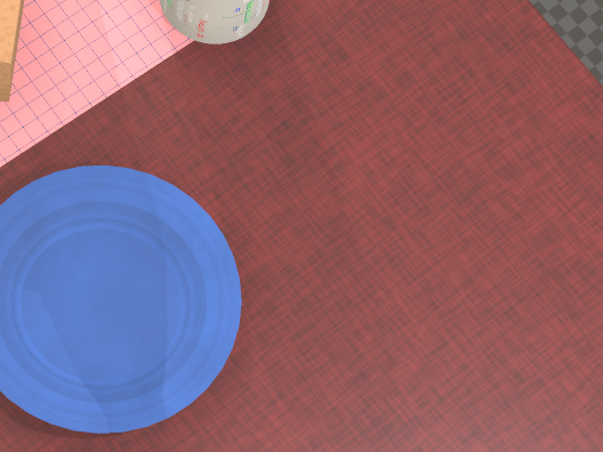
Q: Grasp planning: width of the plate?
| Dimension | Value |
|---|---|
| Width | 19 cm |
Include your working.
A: Physical span ≈ 19.0 cm (given)
No estimate is needed, so the answer is 19.0 cm.
